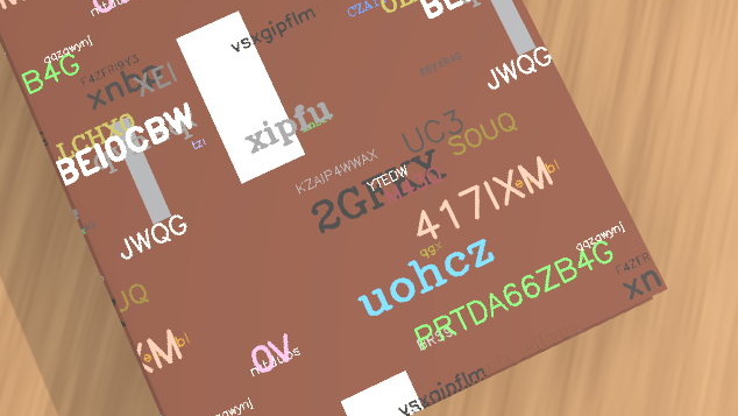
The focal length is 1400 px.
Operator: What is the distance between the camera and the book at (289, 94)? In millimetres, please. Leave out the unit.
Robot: 332
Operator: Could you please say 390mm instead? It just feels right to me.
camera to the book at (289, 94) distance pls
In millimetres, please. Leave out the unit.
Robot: 332
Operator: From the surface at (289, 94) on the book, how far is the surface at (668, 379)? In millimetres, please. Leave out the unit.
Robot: 115
